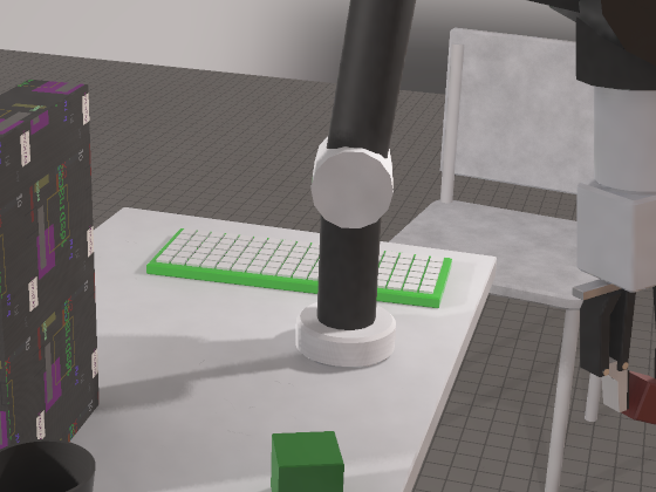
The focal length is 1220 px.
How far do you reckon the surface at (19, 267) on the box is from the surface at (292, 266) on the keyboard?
It's about 21.8in.
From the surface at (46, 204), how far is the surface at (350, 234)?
~13.7in
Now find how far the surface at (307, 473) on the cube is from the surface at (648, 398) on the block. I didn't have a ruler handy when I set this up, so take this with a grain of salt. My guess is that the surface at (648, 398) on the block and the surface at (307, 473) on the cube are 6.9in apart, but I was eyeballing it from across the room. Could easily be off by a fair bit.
About 13in, straight-line.
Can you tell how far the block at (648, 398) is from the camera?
The depth is 30.3in.
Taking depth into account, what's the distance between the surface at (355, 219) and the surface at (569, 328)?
approx 46.8in
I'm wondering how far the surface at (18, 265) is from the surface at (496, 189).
Somewhere around 135.3in.
